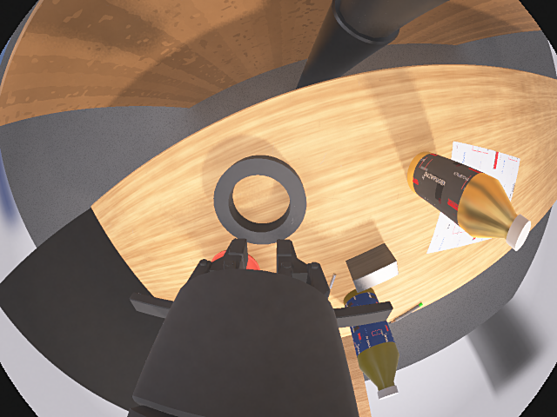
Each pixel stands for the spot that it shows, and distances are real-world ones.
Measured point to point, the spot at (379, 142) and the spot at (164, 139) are 42 inches apart.
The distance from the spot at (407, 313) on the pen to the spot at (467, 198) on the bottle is 15 inches.
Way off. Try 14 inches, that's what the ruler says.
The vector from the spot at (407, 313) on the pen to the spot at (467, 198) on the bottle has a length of 14 inches.
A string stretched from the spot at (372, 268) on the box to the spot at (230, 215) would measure 8 inches.
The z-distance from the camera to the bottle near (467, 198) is 5 inches.
